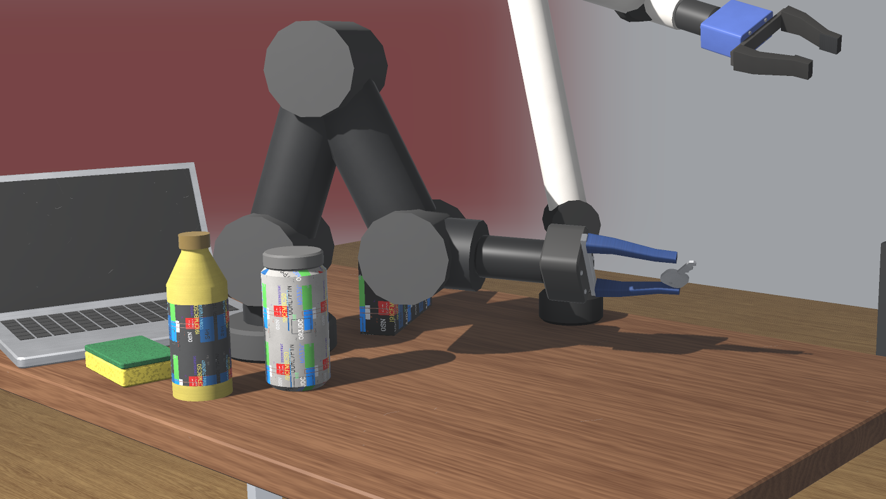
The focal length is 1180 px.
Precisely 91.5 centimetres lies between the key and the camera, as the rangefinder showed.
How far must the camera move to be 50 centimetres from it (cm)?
41.5 centimetres.

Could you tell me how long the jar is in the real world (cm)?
Approx. 10.9 centimetres.

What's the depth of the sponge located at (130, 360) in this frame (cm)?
Approx. 91.8 centimetres.

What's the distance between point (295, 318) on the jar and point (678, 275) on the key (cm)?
Approx. 29.6 centimetres.

